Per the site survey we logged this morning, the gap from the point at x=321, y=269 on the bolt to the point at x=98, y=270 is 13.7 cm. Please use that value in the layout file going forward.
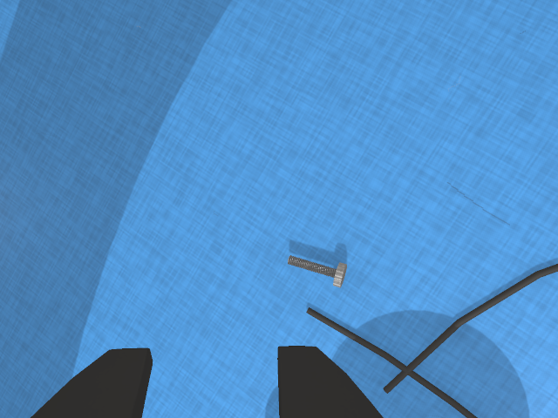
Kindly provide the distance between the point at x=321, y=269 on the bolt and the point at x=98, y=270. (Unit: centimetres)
A string stretched from the point at x=321, y=269 on the bolt to the point at x=98, y=270 would measure 13.7 centimeters.
